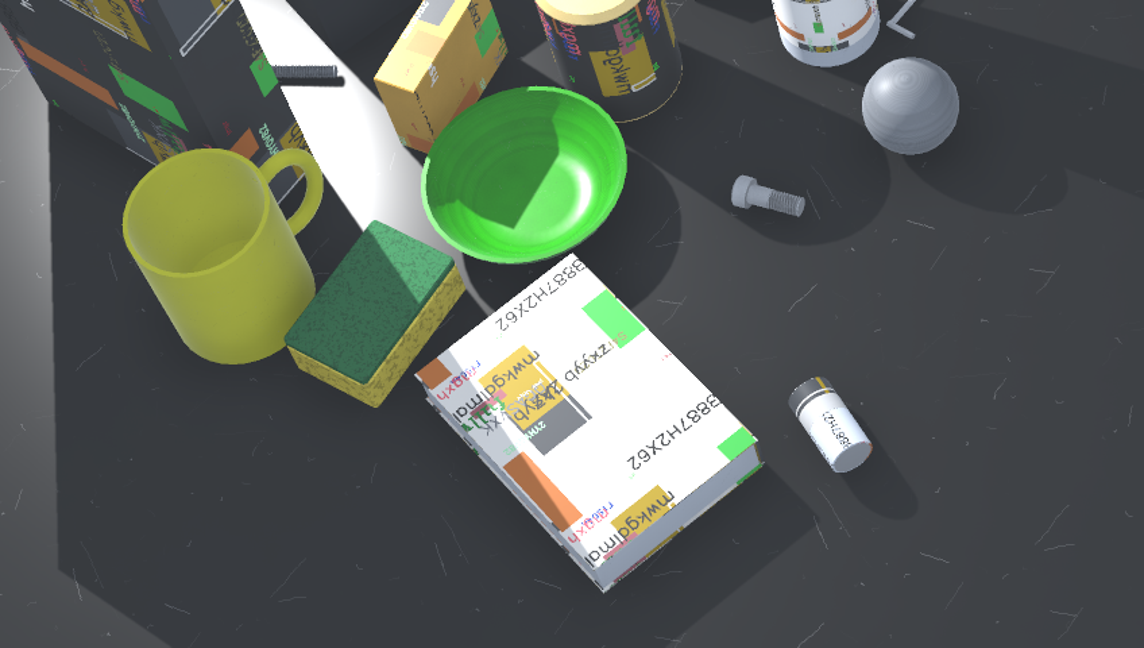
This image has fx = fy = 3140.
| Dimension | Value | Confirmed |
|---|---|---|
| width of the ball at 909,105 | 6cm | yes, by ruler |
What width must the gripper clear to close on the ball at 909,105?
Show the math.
Physical size = 6.0 cm (as stated)
There's nothing to calculate: the width is 6.0 cm.
